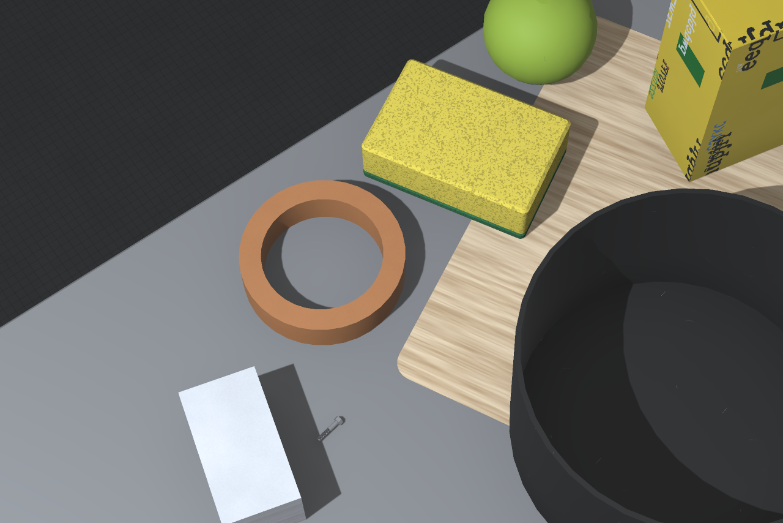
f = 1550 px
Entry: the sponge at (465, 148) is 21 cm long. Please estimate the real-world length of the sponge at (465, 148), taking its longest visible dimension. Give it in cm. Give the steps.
Physical span = 21.0 cm (from the question)
There's nothing to calculate: the length is 21.0 cm.
